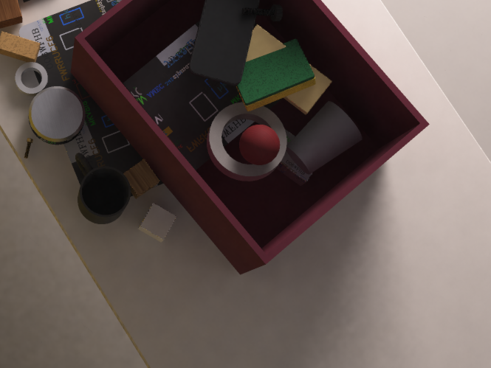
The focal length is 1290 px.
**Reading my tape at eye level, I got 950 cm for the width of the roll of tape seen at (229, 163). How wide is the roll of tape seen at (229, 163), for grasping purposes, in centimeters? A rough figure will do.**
Roughly 11 cm. The 950 cm figure must have the wrong number or unit.

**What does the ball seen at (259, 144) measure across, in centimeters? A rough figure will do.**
Somewhere near 5 cm.

